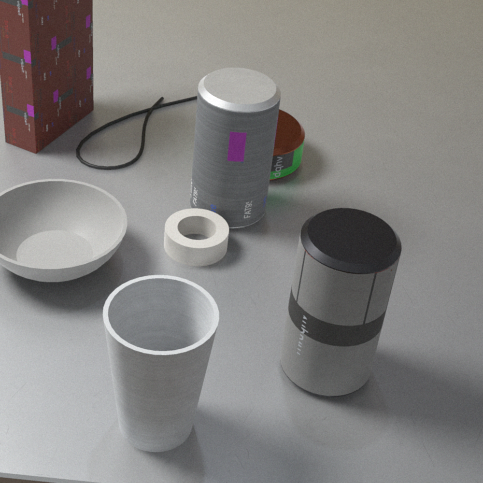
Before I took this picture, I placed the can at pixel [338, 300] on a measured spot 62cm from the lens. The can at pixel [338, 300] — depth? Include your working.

Distance ≈ 62.0 cm, as given
Answer: 62.0 cm
